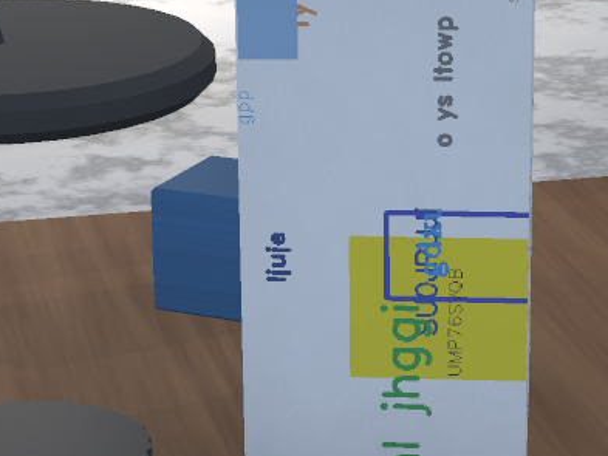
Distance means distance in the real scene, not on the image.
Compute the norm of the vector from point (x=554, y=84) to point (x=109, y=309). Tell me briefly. Straight line: 311 mm.
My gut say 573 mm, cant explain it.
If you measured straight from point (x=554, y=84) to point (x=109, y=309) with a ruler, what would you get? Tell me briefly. 311 mm or so.
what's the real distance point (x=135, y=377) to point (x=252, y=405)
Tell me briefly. About 106 mm apart.
